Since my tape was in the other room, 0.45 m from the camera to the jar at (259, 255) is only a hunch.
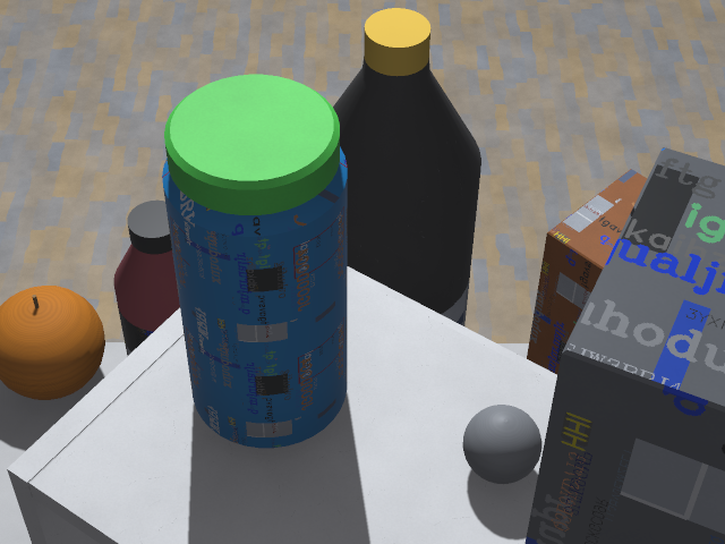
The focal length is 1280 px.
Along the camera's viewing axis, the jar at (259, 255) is 0.41 m out.
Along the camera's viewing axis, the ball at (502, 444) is 0.47 m out.
